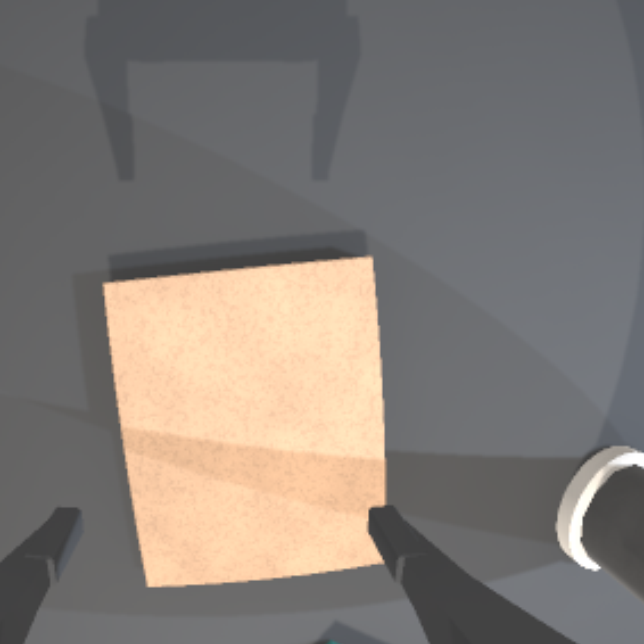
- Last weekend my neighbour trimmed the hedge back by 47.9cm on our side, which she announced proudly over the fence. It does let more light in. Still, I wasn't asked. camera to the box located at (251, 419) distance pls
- The depth of the box located at (251, 419) is 27.5cm.
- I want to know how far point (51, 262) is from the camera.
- The range from the camera to point (51, 262) is 26.9cm.
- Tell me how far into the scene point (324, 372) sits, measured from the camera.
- The distance from the camera to point (324, 372) is 27.9cm.
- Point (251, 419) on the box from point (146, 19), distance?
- The segment joining point (251, 419) on the box and point (146, 19) has a length of 23.8cm.
